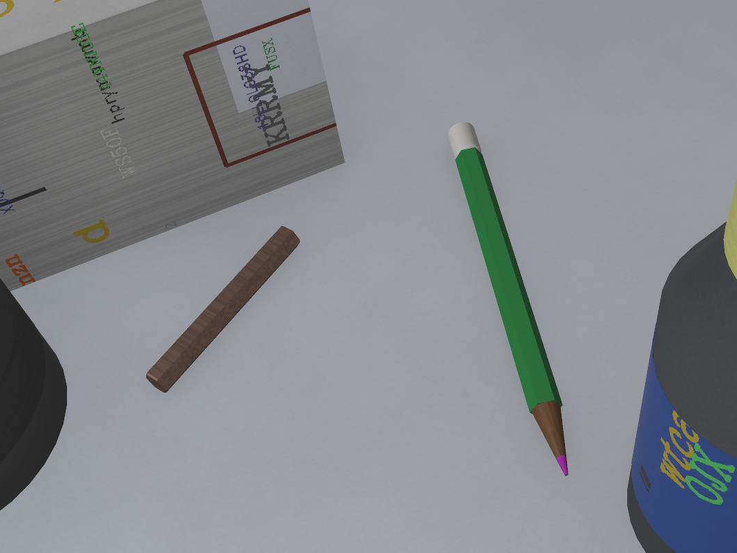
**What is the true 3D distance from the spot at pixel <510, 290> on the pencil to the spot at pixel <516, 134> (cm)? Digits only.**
6.6

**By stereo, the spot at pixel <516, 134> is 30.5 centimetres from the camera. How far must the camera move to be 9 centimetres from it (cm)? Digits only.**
21.5

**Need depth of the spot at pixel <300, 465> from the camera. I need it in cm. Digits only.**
24.7

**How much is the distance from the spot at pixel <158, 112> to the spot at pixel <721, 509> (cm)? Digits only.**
17.3

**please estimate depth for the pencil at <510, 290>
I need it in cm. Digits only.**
26

